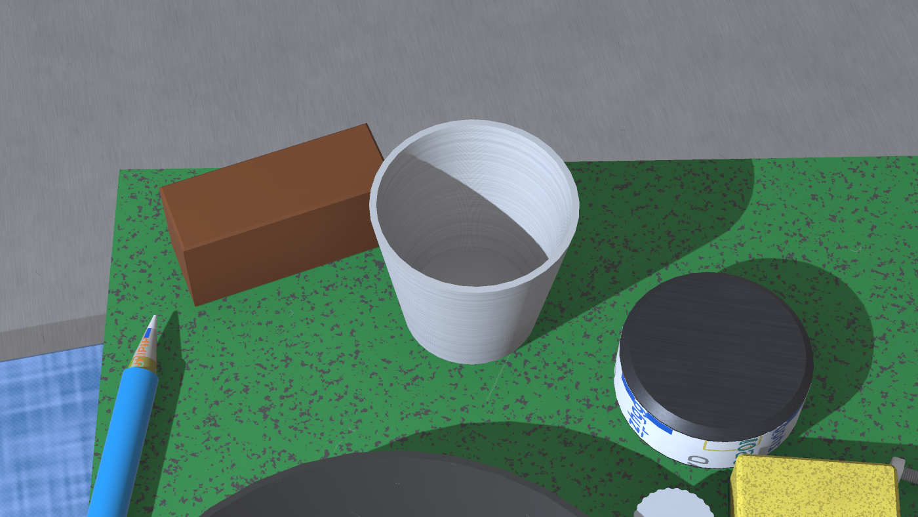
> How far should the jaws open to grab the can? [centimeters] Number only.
8.3
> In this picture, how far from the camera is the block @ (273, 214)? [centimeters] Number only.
77.8
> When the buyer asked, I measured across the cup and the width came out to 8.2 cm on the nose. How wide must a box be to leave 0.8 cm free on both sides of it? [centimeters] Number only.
9.8
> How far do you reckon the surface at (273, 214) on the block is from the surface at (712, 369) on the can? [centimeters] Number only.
19.6
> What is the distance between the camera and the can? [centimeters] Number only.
72.2
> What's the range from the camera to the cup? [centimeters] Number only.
78
